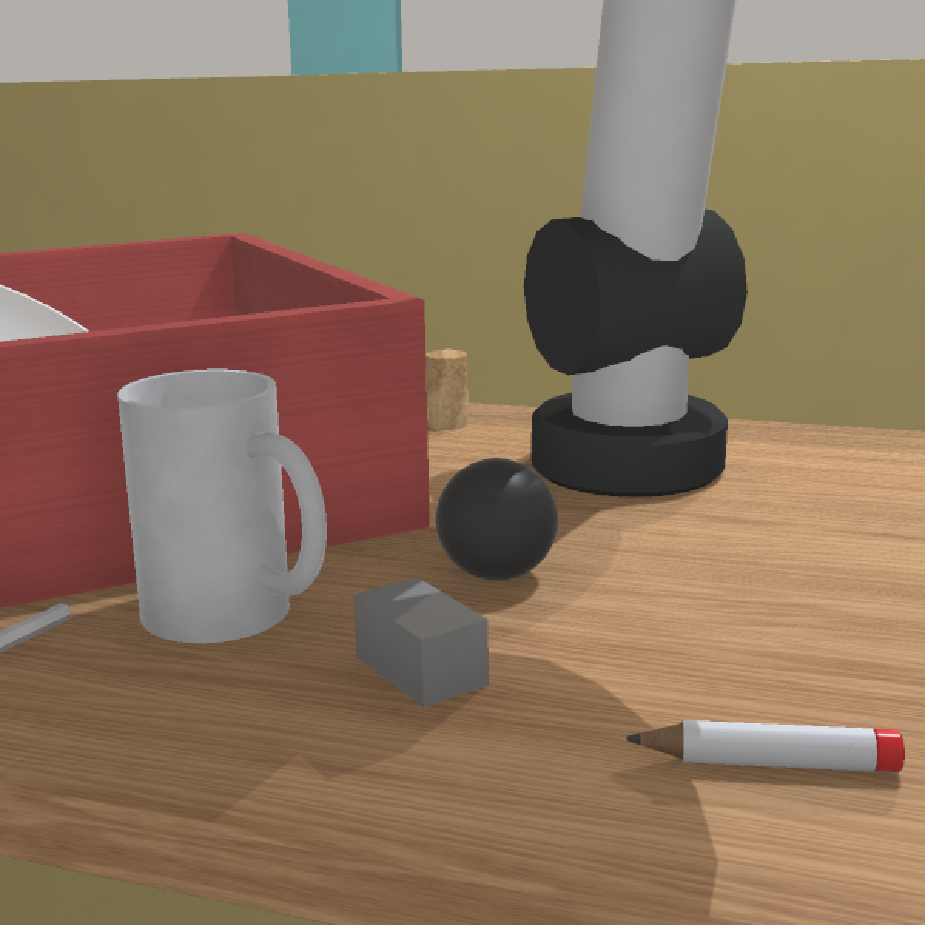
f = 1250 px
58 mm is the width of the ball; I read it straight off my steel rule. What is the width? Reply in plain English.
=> No need to estimate: it's 58 mm.
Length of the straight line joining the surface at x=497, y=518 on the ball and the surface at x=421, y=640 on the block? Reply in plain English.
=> I get 111 mm.
